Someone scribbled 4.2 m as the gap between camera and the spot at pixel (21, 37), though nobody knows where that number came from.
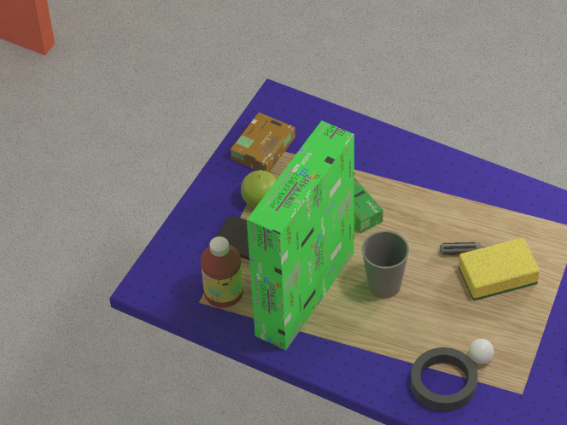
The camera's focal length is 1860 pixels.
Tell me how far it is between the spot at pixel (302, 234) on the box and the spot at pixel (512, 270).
0.39 m
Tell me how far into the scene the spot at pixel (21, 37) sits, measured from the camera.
4.49 m
